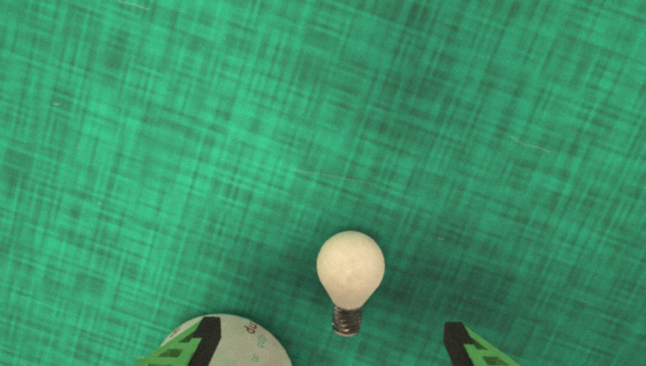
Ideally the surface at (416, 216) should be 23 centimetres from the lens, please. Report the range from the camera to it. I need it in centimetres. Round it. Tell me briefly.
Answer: About 20 centimetres from the camera.
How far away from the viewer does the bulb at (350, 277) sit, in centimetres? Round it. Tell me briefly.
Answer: Depth: 18 centimetres.
